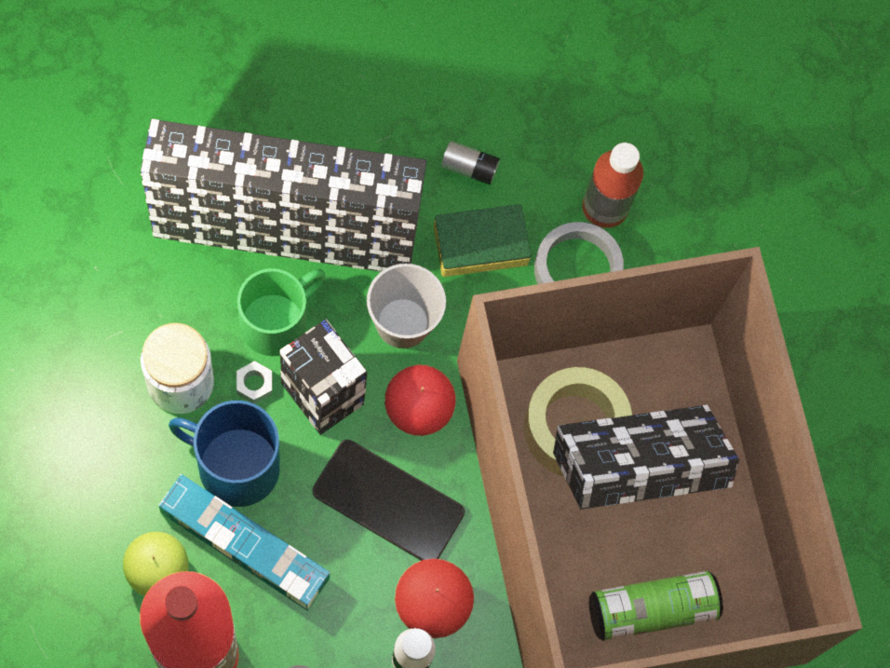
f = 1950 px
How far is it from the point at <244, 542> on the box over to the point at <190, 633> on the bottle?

My estimate is 0.28 meters.

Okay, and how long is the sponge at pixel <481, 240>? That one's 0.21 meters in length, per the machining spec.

0.21 meters.

